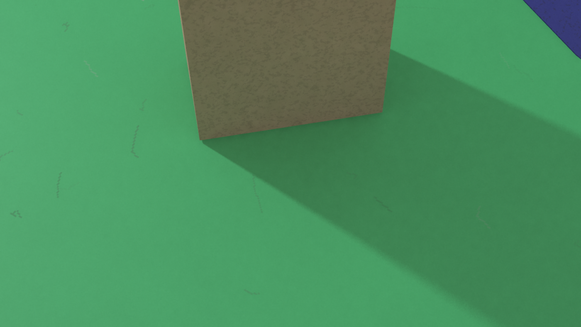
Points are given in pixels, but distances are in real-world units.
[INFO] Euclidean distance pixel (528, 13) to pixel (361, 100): 3.6 inches.
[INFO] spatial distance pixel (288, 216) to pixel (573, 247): 4.2 inches.
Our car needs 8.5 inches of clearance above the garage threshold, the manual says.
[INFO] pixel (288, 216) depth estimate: 15.1 inches.
